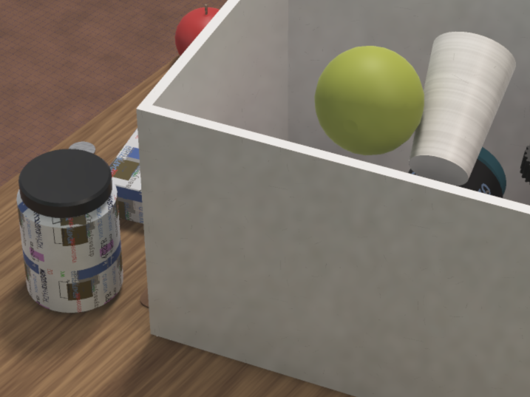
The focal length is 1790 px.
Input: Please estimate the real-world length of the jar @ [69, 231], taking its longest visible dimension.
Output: 0.13m.
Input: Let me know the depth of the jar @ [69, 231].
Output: 1.37m.
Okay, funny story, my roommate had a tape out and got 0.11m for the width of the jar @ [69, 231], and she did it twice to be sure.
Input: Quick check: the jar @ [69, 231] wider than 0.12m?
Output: No.
